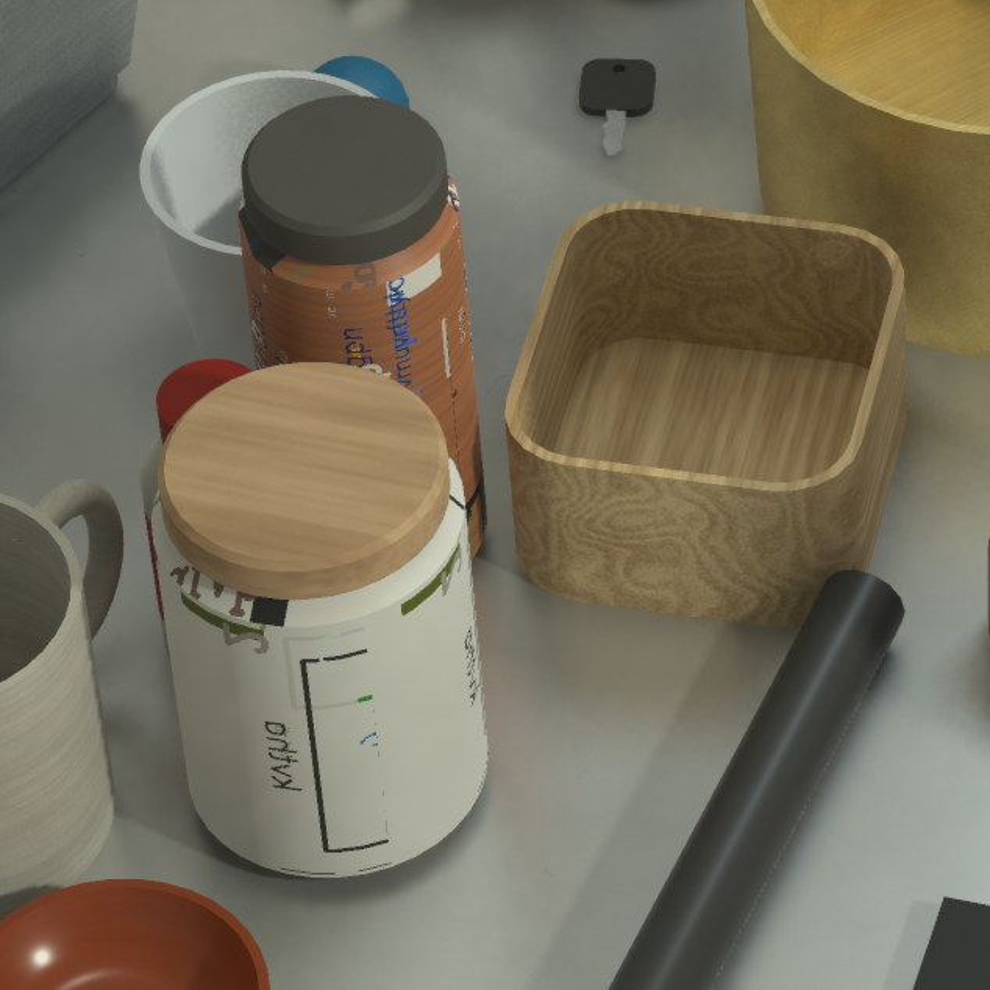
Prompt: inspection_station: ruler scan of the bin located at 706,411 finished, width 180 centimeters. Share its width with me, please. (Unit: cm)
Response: I think there's been a mix-up: it looks like 12 centimeters, not 180 centimeters.

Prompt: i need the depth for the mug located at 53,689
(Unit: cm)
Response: ~171 centimeters

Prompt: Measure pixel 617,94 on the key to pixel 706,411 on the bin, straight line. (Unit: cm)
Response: ~14 centimeters

